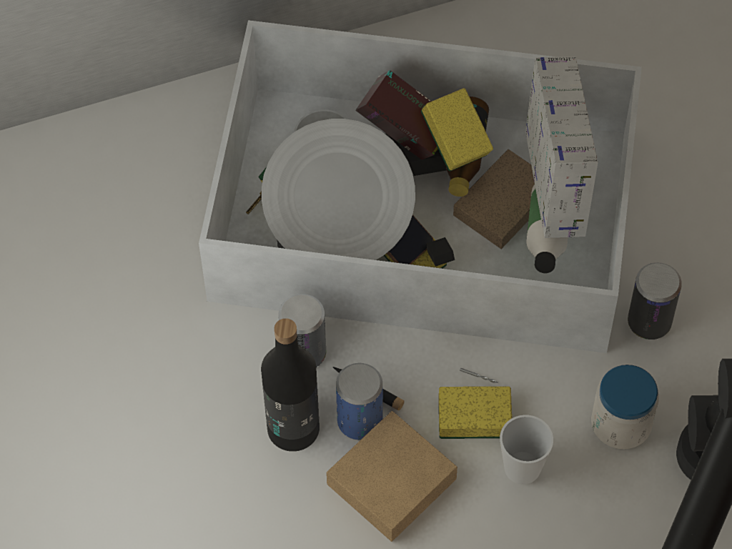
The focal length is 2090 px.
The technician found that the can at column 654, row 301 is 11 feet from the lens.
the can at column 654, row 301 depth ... 11 feet
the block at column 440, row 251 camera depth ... 11 feet
